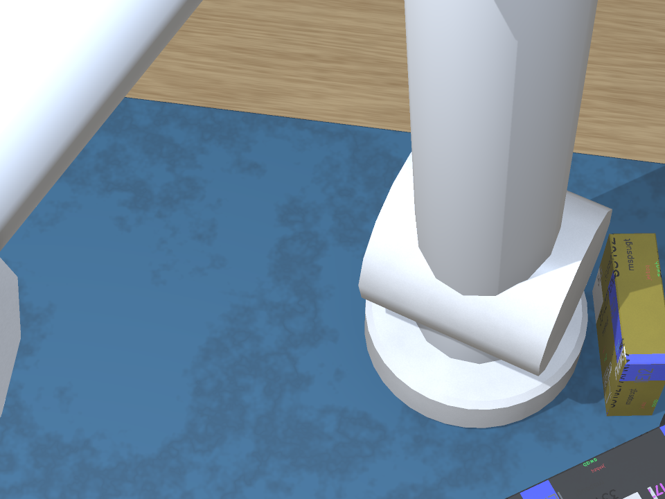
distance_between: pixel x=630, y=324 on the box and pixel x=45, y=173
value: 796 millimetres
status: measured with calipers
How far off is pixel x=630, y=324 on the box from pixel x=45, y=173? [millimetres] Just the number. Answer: 796
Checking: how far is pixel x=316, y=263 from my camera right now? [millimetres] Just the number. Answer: 1348
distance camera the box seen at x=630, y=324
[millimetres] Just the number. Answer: 1214
